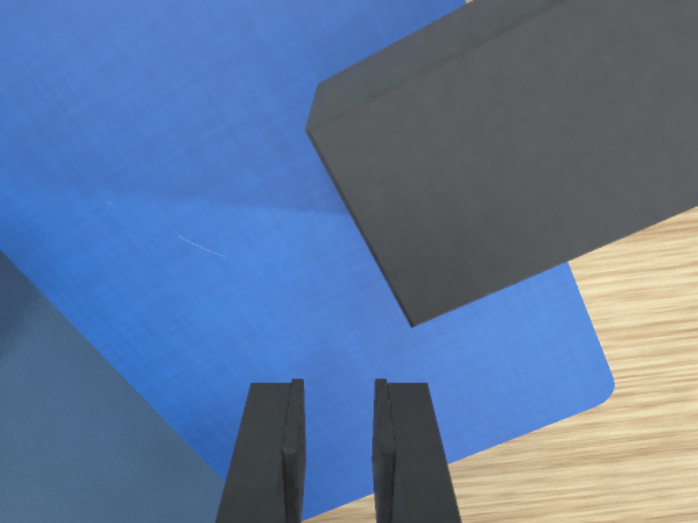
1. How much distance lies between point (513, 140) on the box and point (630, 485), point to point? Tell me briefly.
Approximately 6.4 inches.
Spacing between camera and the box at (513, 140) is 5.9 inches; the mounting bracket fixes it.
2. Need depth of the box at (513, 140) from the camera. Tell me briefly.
You said it's 5.9 inches.
